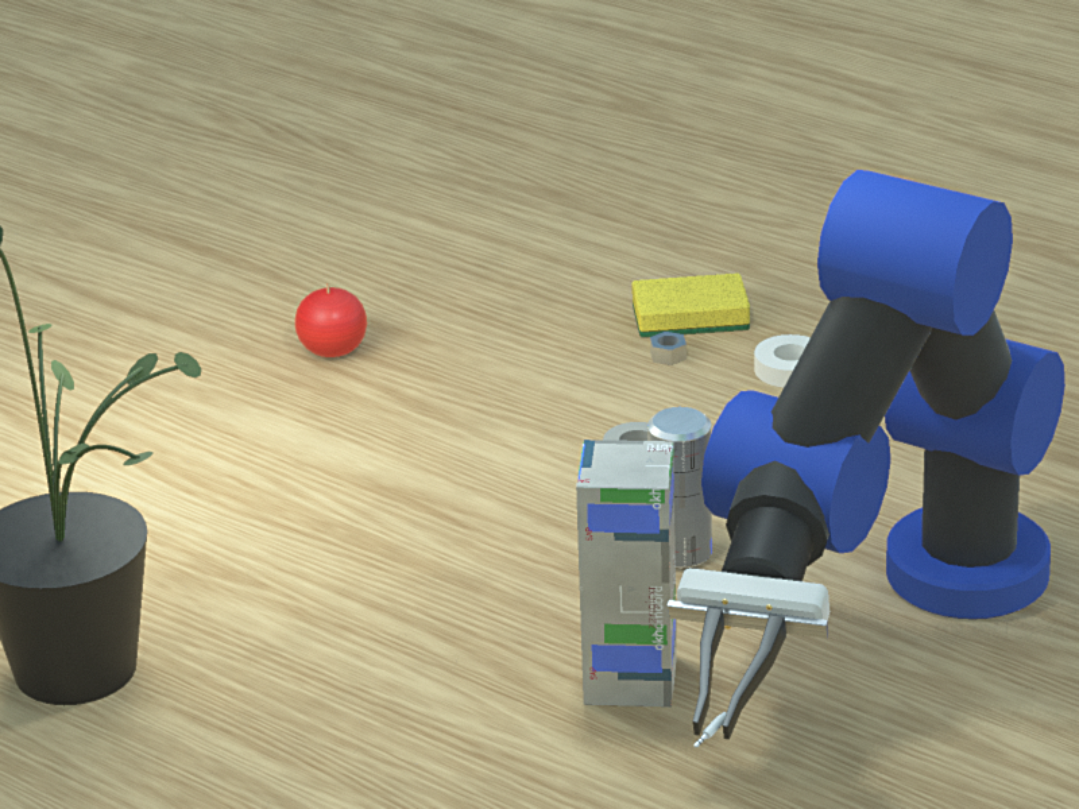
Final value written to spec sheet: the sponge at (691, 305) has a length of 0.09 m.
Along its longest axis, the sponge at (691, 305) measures 0.09 m.
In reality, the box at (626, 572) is 0.06 m wide.
